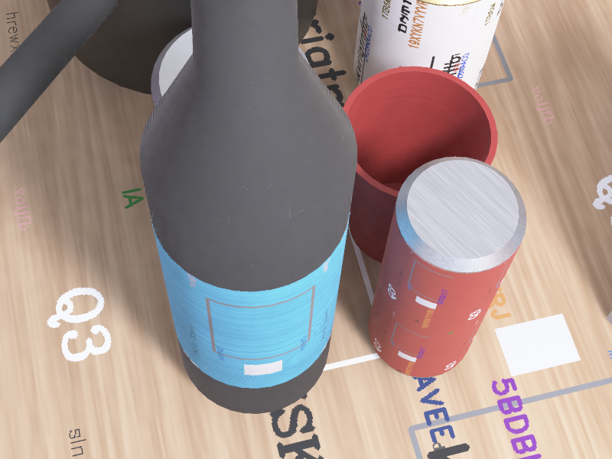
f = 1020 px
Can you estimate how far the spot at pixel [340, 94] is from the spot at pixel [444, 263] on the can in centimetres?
21.7
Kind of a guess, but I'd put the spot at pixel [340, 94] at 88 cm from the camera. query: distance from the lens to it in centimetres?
59.2
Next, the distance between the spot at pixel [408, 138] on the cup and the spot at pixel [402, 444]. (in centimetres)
15.6
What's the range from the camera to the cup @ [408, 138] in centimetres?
52.9
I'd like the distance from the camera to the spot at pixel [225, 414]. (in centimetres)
50.3
